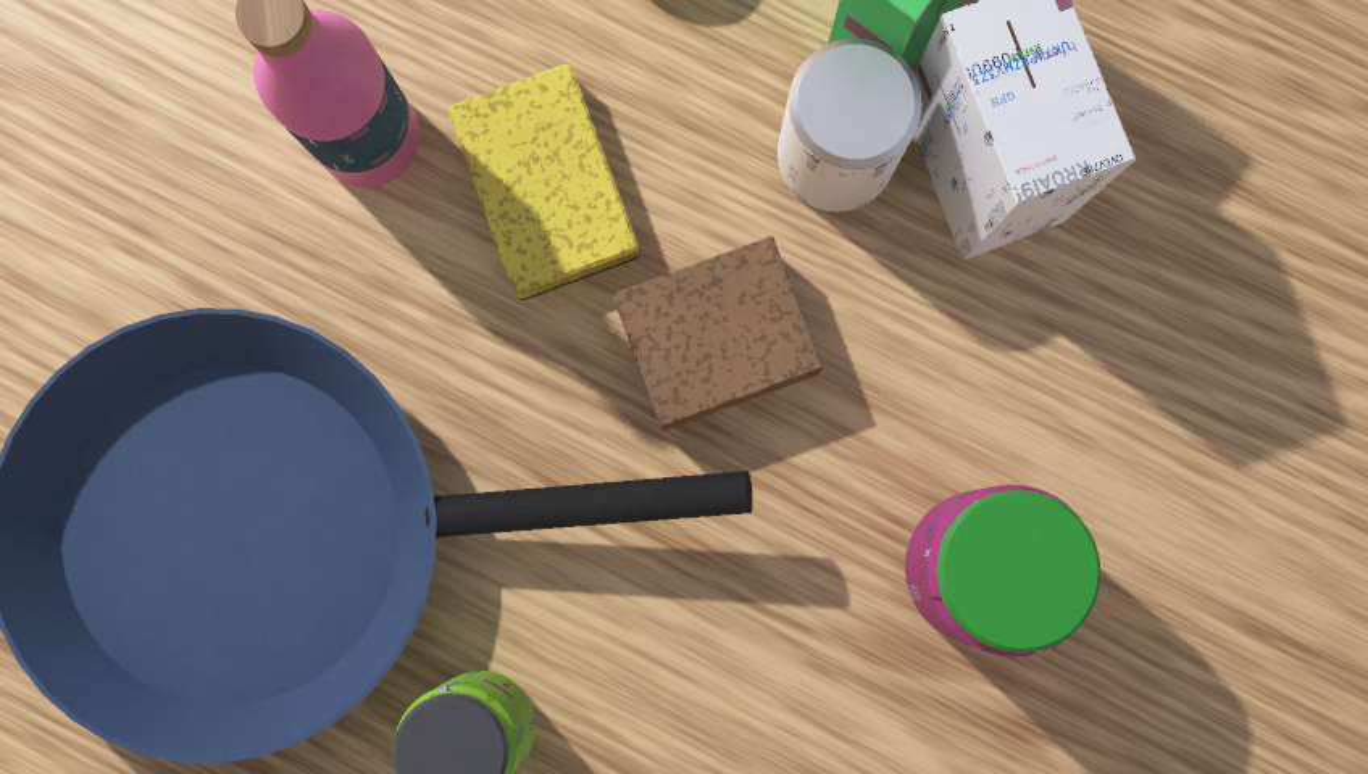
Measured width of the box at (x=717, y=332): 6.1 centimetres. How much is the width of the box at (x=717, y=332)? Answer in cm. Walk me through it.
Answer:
True size ≈ 6.1 cm (from the question)
So the width is 6.1 cm.
